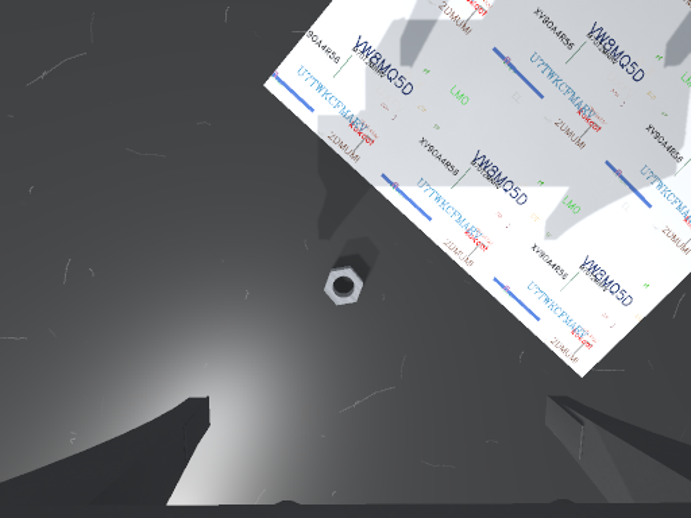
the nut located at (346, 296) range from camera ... 16.2 centimetres
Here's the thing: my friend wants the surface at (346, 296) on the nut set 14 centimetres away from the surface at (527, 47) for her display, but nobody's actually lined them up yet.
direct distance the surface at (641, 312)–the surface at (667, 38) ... 12.6 centimetres
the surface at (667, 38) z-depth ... 15.3 centimetres
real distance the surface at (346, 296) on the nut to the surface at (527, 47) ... 13.8 centimetres
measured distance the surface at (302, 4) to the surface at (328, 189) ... 8.1 centimetres
